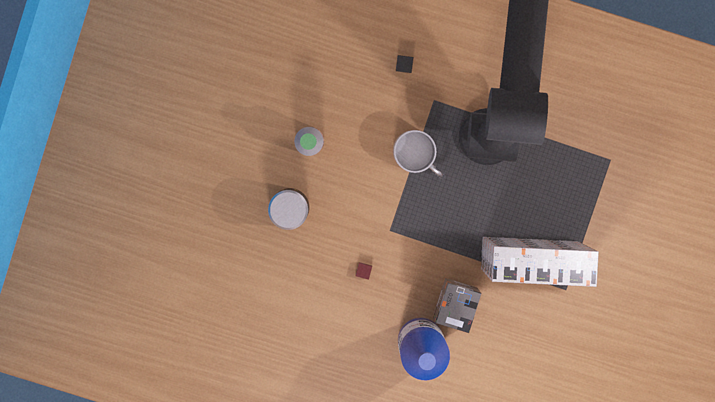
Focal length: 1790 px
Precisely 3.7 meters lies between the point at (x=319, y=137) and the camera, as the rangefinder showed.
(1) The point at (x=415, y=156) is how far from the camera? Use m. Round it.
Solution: about 3.8 meters
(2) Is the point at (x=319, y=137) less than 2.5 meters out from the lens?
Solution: no
